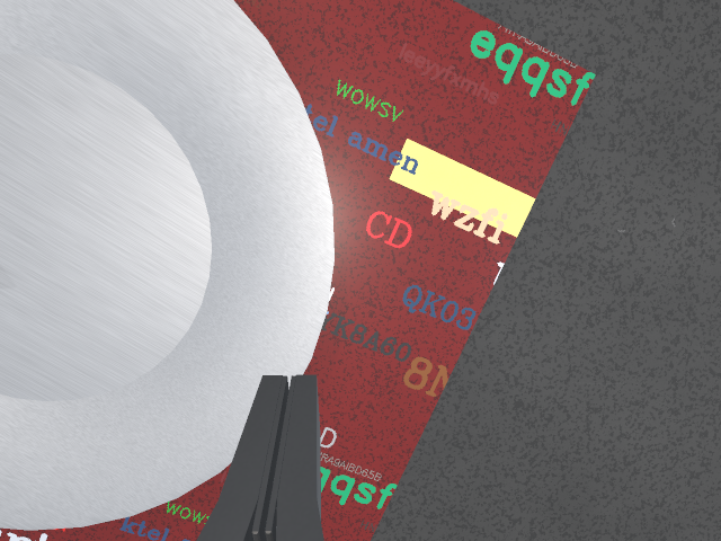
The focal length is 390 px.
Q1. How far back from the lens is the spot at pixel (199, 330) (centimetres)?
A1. 18.3 cm

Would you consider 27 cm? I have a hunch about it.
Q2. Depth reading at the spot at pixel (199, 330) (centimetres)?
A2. 18.3 cm

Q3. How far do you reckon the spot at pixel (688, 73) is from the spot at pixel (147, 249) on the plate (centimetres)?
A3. 26.8 cm

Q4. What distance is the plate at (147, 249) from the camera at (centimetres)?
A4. 17.8 cm

